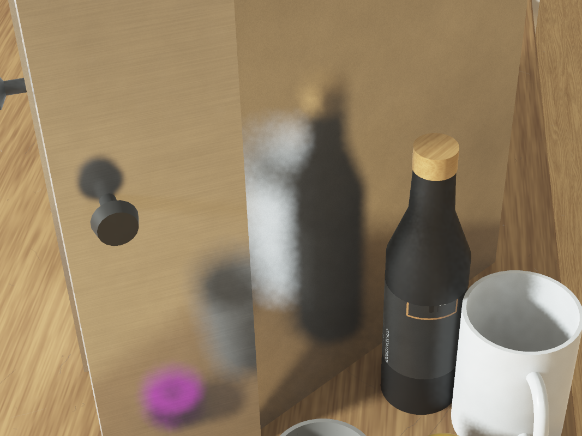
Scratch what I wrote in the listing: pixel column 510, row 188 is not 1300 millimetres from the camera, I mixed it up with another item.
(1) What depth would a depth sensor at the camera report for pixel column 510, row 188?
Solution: roughly 1072 millimetres
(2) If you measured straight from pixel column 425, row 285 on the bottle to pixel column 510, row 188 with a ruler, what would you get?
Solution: roughly 328 millimetres
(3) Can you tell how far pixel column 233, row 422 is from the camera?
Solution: roughly 821 millimetres
